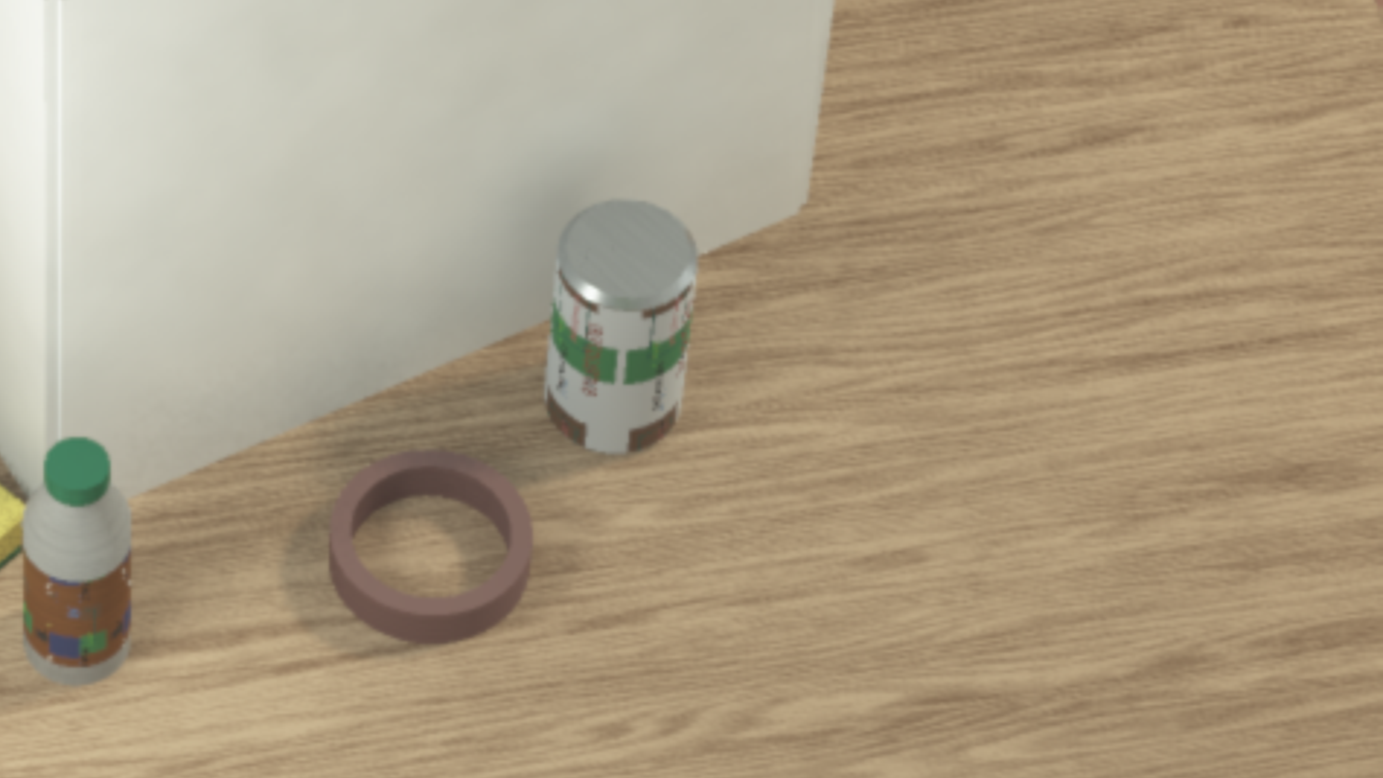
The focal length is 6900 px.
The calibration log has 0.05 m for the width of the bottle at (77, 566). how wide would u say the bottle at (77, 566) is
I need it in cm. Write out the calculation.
Real size ≈ 5.0 cm (from the question)
No estimate is needed, so the answer is 5.0 cm.
